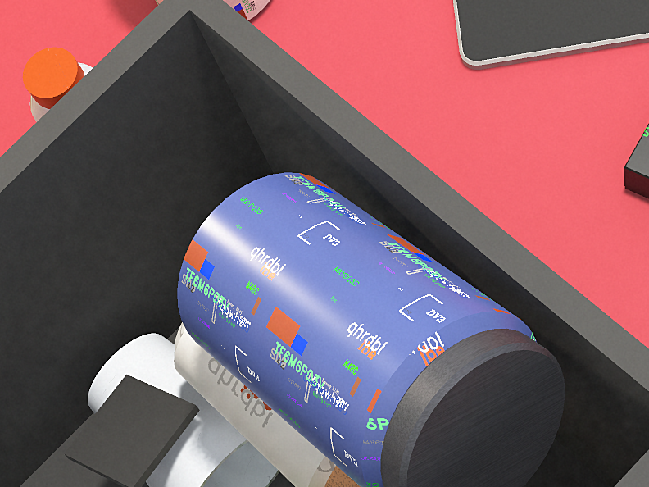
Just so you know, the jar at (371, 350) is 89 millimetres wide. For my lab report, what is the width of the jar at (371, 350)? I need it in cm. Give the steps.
True span ≈ 8.9 cm (your figure)
So the width is 8.9 cm.
